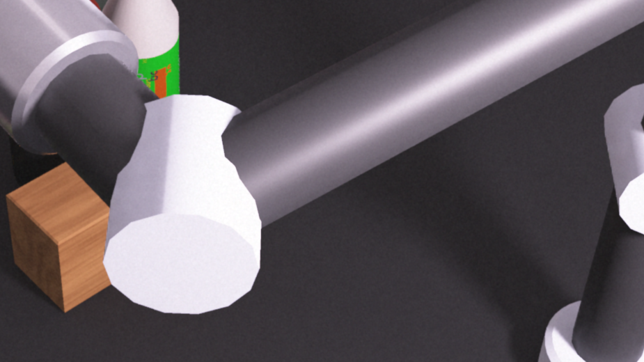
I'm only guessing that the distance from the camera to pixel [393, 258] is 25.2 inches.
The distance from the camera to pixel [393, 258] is 40.2 inches.
